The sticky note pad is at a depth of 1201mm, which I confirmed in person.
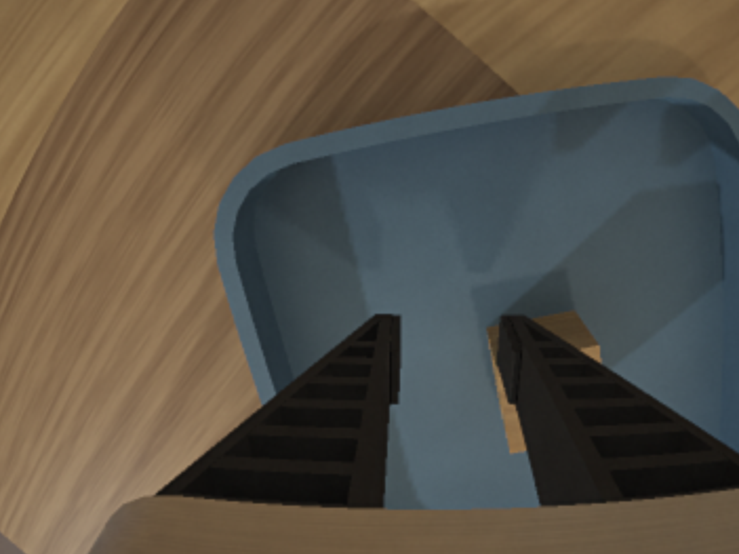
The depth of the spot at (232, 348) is 197mm.
